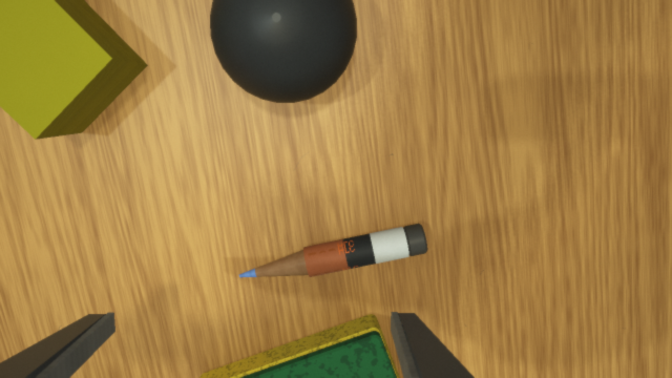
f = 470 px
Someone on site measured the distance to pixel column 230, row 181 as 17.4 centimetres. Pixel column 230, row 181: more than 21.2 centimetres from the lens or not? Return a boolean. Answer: False
